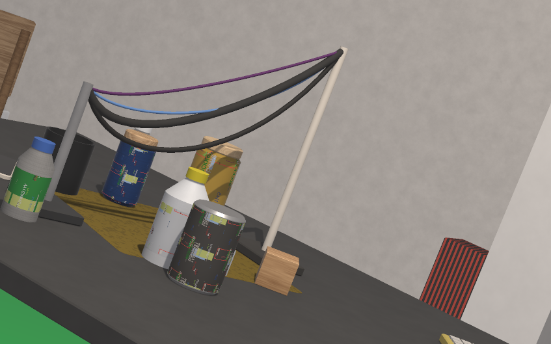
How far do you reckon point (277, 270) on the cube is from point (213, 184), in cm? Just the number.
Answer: 25
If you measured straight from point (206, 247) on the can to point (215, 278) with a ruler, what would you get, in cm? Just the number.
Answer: 5
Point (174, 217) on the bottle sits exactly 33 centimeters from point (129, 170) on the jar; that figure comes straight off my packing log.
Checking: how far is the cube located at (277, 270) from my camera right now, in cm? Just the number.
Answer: 173
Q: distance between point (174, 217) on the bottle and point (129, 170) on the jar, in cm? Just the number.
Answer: 33
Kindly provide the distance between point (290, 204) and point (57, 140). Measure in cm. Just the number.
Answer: 359
